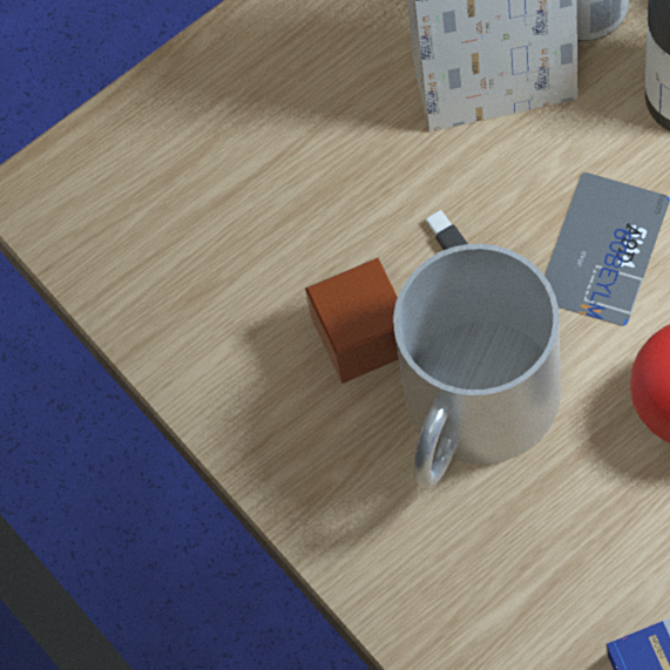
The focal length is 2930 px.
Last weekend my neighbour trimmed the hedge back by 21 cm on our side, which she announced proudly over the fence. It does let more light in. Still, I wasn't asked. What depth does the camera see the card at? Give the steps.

Physical size ≈ 5.3 cm
Edges: (560, 233), (648, 263)
Size in pixels = √((648 − 560)² + (263 − 233)²) = 93 px
Distance from the camera = focal length × physical size / size in pixels = 2930 × 5.3 / 93 = 167.0 cm
